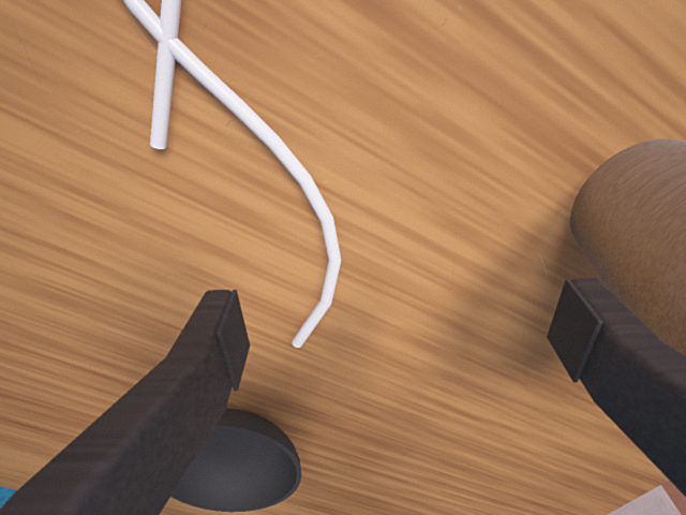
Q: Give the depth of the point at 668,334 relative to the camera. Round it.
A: approx. 12 cm
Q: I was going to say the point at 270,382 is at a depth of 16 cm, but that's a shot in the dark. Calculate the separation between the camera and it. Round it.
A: approx. 25 cm
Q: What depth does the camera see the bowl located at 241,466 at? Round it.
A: approx. 28 cm
